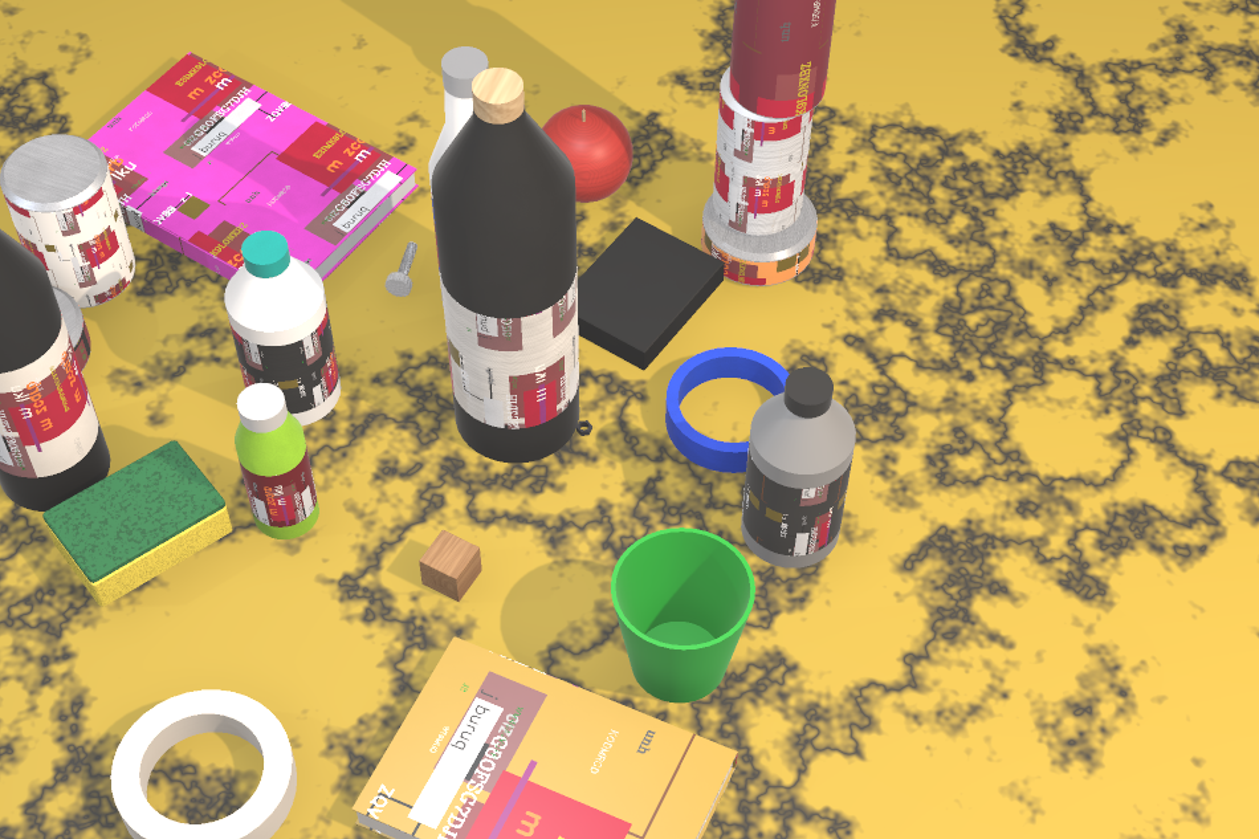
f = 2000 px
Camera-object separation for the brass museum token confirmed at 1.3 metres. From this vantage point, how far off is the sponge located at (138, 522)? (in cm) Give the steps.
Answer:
True size ≈ 10.6 cm
Opposite edges: (68, 562), (208, 480)
Size in pixels = √((208 − 68)² + (562 − 480)²) = 162 px
Distance from the camera = focal length × true size ÷ size in pixels = 2000 × 10.6 ÷ 162 = 130.9 cm
